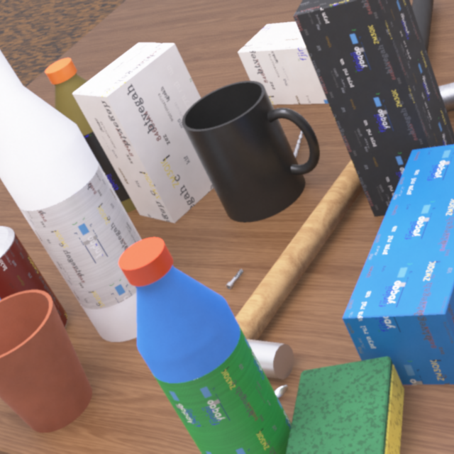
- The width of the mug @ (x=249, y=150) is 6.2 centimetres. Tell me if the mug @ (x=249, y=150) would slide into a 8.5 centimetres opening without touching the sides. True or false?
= true
